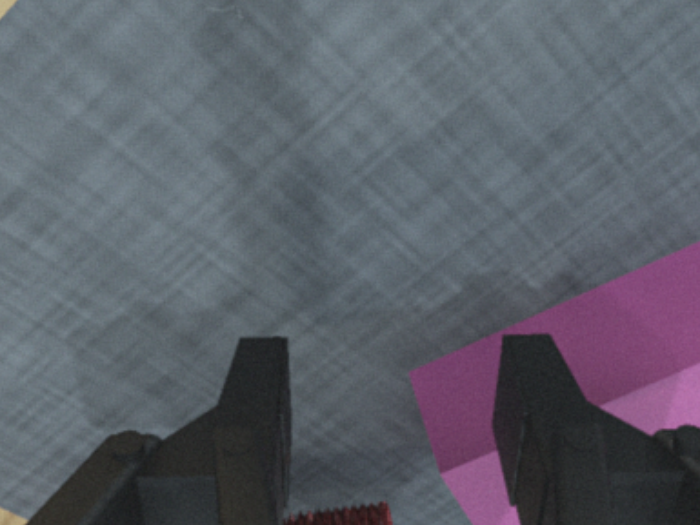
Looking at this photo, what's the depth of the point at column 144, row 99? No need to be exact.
13 cm
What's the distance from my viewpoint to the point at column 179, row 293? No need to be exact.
15 cm
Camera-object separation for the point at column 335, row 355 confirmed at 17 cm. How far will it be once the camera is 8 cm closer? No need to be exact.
9 cm
